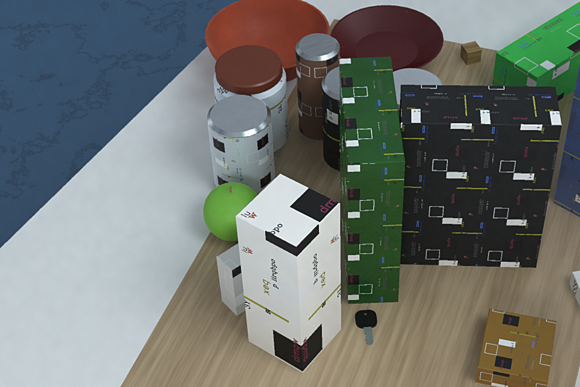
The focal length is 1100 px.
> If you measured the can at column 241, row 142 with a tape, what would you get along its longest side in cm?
10.4cm
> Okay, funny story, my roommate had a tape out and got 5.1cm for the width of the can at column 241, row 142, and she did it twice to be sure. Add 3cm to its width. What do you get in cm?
8.1cm
